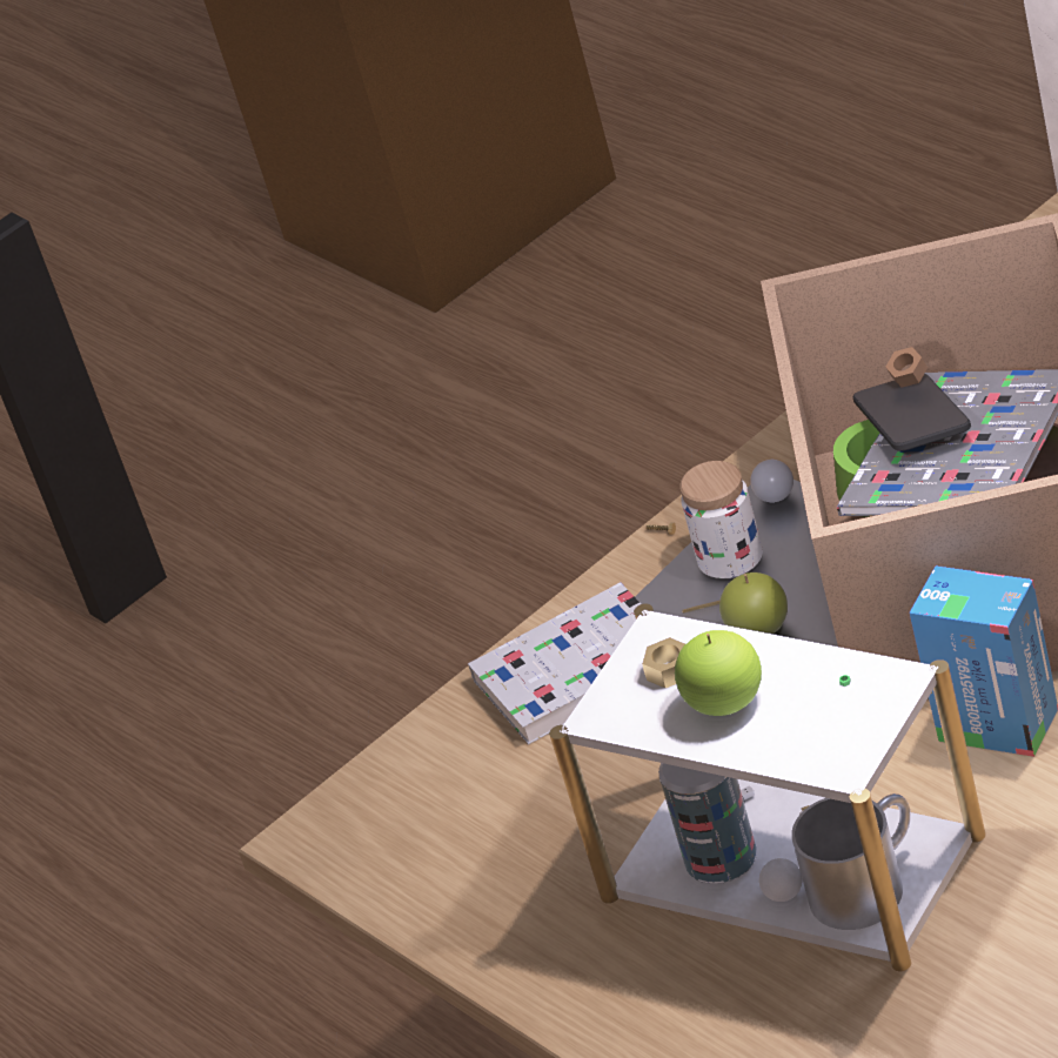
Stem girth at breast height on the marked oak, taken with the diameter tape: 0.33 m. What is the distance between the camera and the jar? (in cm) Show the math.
Real size: about 11.5 cm
Edges: (705, 462), (734, 576)
Size in the image = sqrt((734 - 705)^2 + (576 - 462)^2) = 118 px
Focal length: about 3900 px
Depth = focal length * real size / size in the image = 3900 * 11.5 / 118 = 380.1 cm
